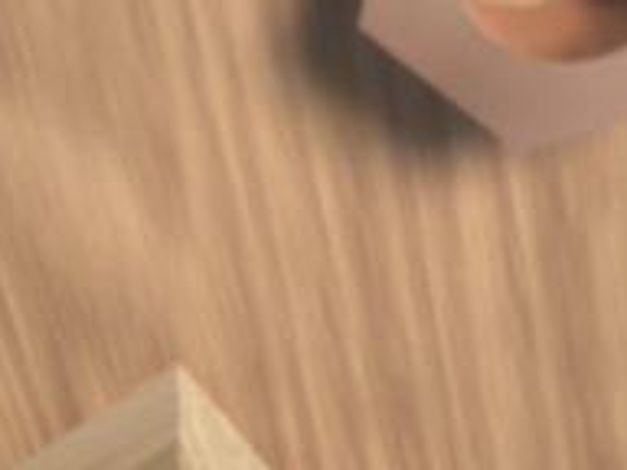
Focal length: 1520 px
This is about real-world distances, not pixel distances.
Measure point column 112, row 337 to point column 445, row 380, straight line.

0.043 m.

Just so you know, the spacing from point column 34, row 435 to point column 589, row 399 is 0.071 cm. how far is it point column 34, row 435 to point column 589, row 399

That 0.071 cm doesn't fit this picture. I'd estimate 0.071 m.

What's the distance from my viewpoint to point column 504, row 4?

0.179 m.

